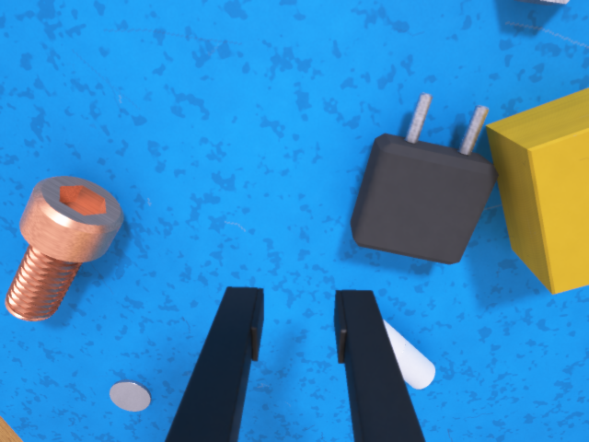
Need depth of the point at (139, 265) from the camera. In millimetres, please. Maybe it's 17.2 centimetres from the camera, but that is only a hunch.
176 millimeters.

